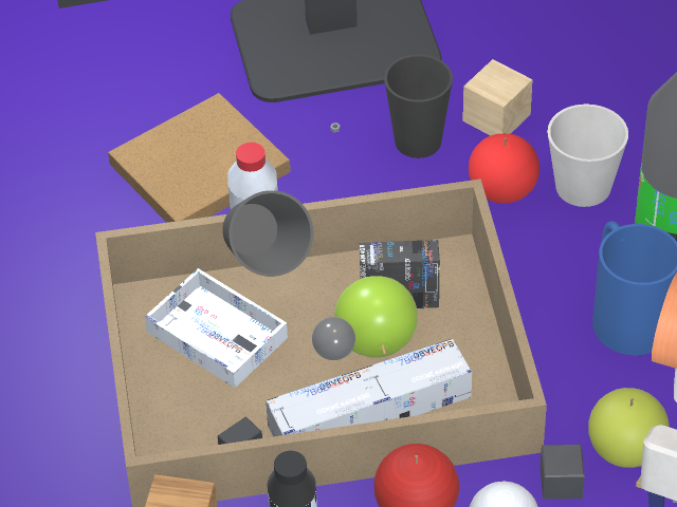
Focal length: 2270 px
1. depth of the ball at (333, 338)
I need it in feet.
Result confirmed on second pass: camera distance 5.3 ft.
Based on your figure, 5.3 ft.
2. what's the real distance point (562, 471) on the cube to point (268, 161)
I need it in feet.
Straight line: 1.1 ft.
